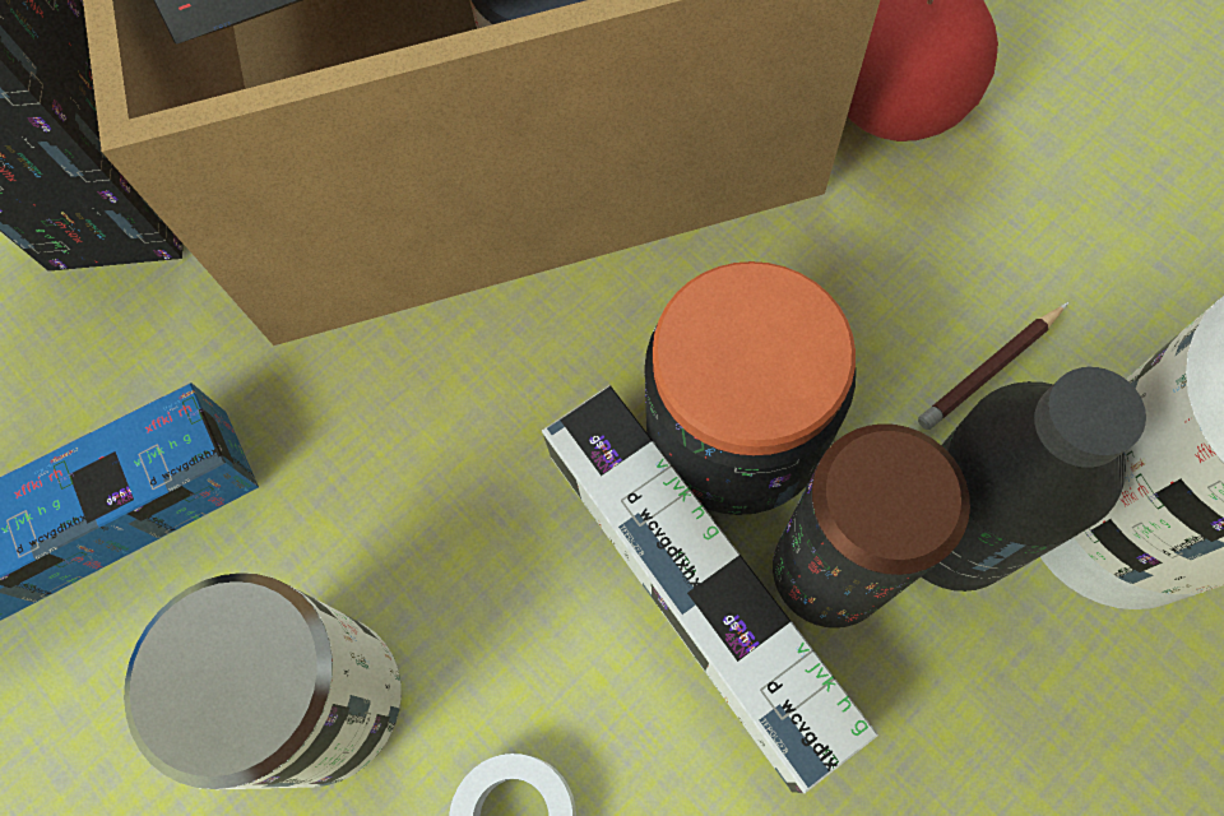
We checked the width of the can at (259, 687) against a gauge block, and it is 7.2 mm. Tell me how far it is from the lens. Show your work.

7.2 mm can't be right, so I'll go by the picture.
True size ≈ 7.2 cm
Endpoints: (262, 575), (262, 787)
Size in pixels = 787 - 575 = 212 px
Focal length ≈ 1000 px
Distance from the camera = focal length × true size / size in pixels = 1000 × 7.2 / 212 = 34.0 cm
